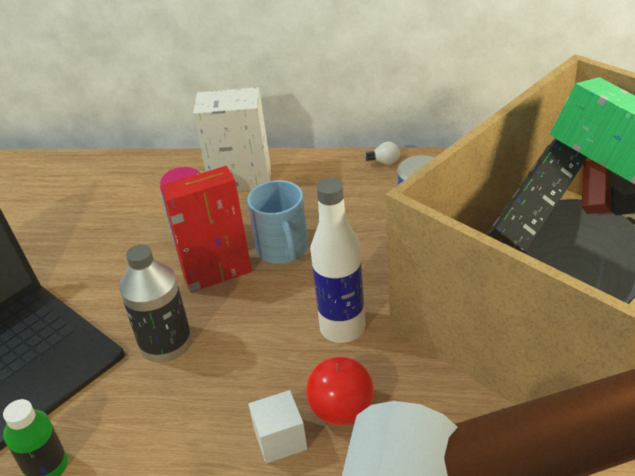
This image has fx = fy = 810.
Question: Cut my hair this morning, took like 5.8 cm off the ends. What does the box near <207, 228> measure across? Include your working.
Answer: Depth ≈ 108.7 cm
Edge pixels: (173, 238), (242, 220)
Span in pixels = √((242 - 173)² + (238 - 220)²) = 71 px
Actual span = depth · span in pixels / focal length = 108.7 · 71 / 810 = 9.5 cm
